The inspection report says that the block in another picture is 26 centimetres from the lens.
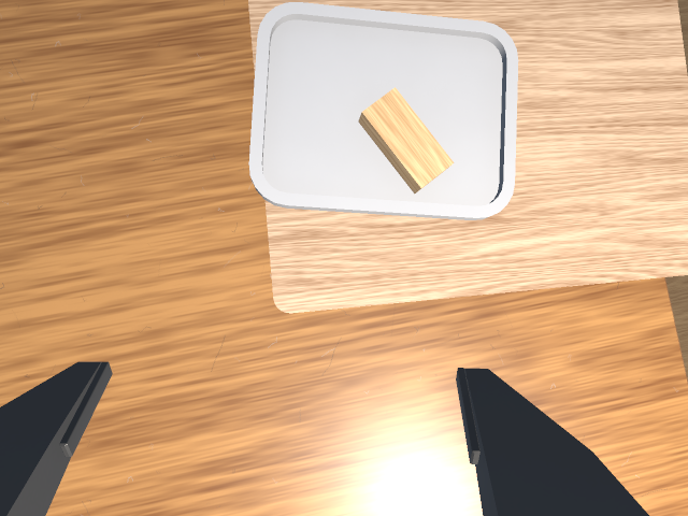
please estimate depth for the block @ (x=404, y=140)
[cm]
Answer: 33.4 cm
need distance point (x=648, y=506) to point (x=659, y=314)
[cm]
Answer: 12 cm
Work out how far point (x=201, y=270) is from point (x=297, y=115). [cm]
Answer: 10.9 cm
